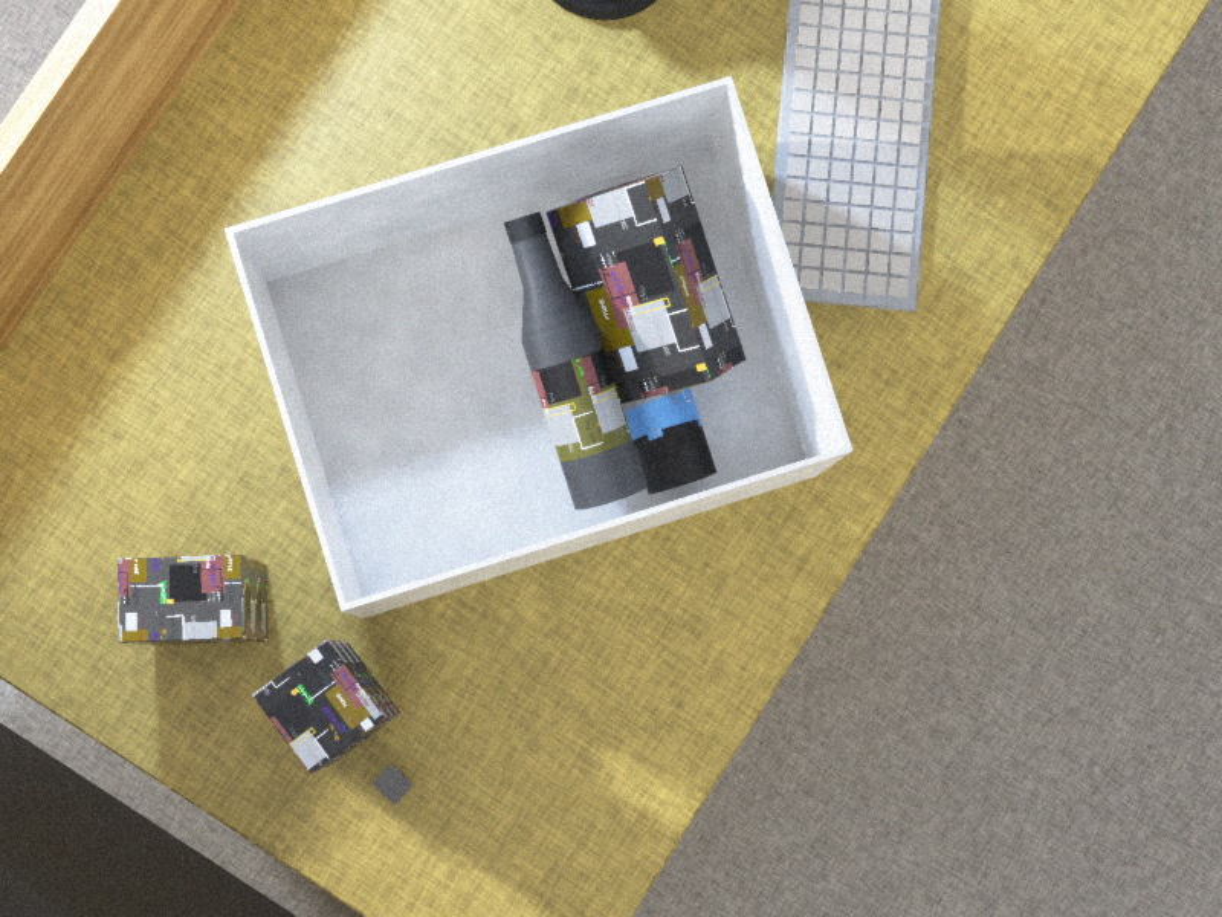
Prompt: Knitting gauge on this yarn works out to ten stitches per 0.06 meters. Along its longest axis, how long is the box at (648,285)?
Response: 0.16 meters

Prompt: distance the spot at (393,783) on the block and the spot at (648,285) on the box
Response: 0.47 meters

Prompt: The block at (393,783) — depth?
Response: 1.88 meters

